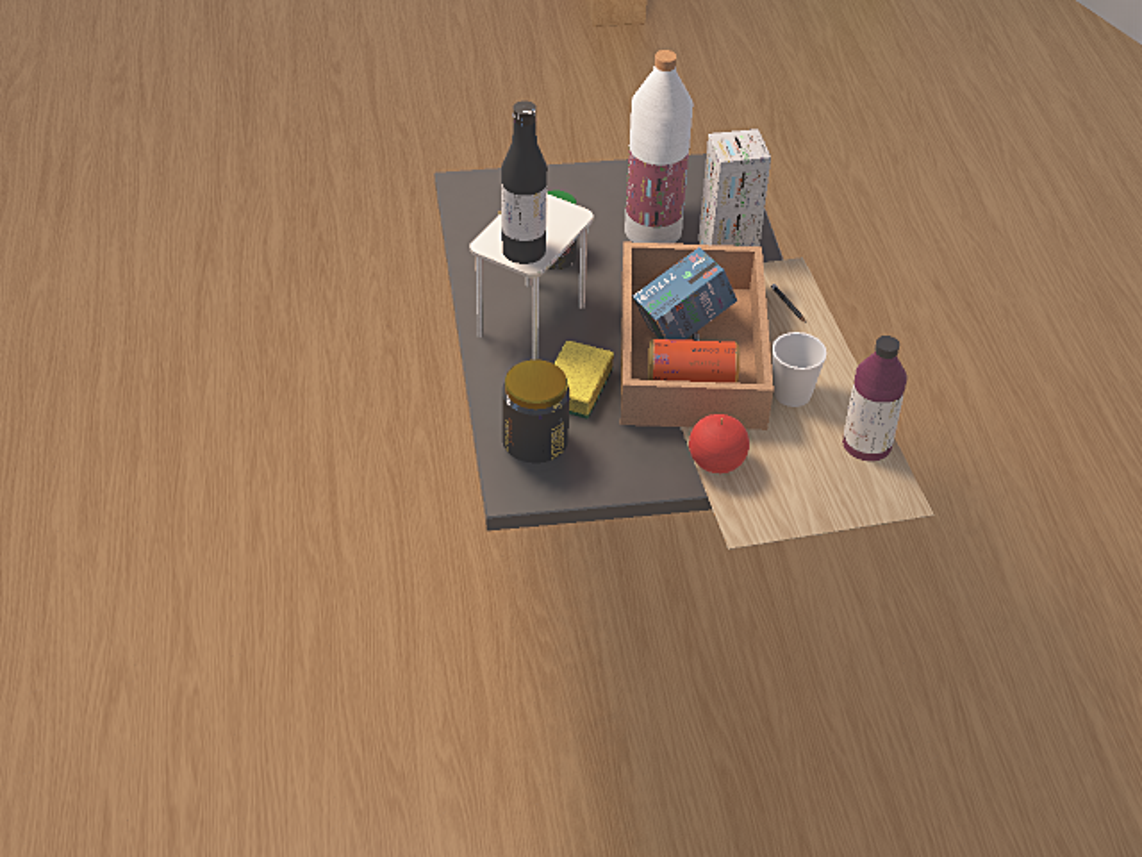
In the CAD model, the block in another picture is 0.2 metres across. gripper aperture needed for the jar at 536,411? Roughly 0.09 metres.
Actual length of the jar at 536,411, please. Probably 0.13 metres.
